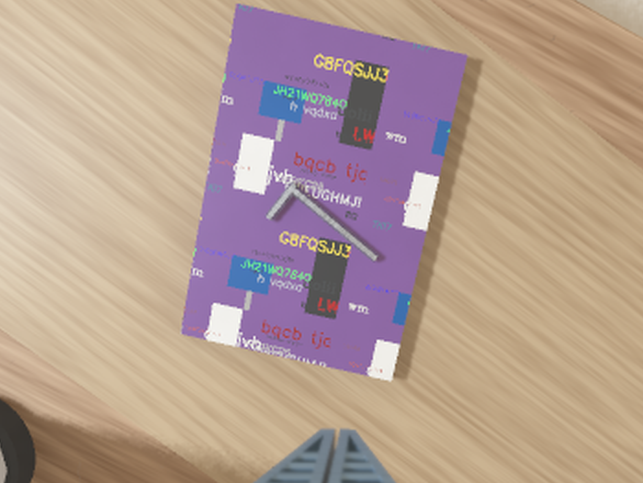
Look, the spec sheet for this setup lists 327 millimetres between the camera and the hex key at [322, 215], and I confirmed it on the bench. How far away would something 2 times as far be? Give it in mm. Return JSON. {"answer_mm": 654}
